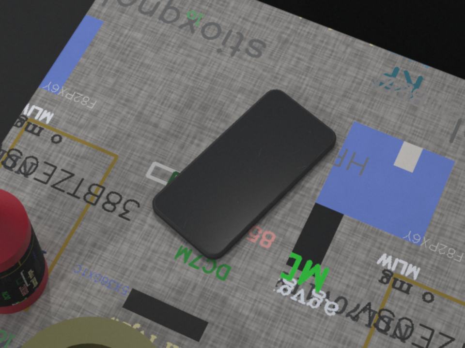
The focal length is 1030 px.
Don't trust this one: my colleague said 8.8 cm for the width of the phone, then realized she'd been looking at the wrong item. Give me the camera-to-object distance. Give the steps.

True size ≈ 6.8 cm
Edge pixels: (214, 141), (275, 203)
Size in the image = √((275 − 214)² + (203 − 141)²) = 87 px
Depth = focal length × true size ÷ size in the image = 1030 × 6.8 ÷ 87 = 80.5 cm
